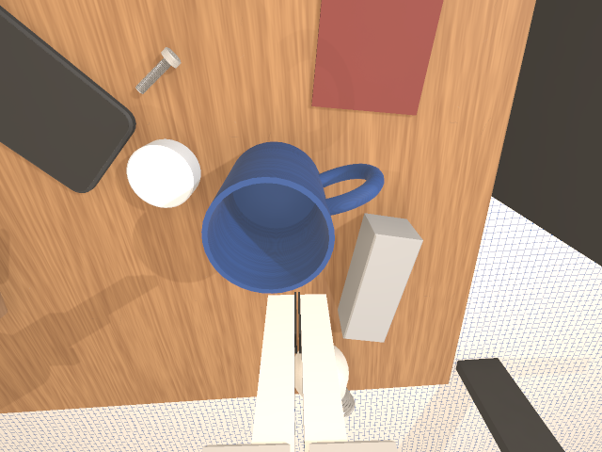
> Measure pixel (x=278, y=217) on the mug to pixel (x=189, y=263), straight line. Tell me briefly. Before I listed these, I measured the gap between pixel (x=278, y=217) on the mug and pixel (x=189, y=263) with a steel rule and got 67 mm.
I get 67 mm.
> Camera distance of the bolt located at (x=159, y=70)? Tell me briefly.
That's 146 mm.
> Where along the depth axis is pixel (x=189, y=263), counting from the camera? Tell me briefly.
It's 201 mm away.
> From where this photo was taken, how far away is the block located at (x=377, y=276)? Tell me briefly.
175 mm from the camera.
